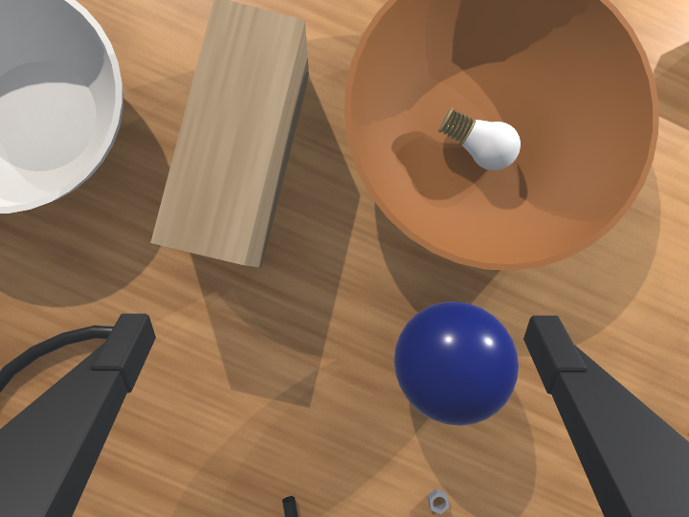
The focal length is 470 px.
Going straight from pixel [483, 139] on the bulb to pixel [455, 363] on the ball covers 11 cm.
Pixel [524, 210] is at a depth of 24.5 cm.
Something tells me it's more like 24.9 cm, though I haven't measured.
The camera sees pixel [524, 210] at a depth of 24.5 cm.
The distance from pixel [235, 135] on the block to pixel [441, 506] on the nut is 21 cm.
